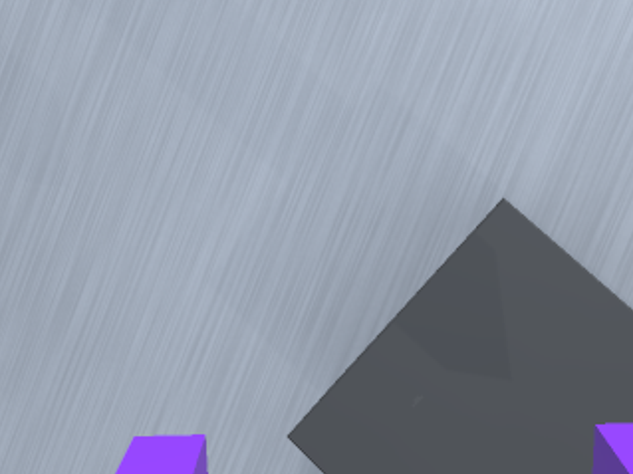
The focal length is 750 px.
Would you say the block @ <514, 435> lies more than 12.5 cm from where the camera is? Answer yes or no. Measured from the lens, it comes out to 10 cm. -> No.
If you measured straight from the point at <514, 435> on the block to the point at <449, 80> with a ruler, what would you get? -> It comes to 5.9 cm.
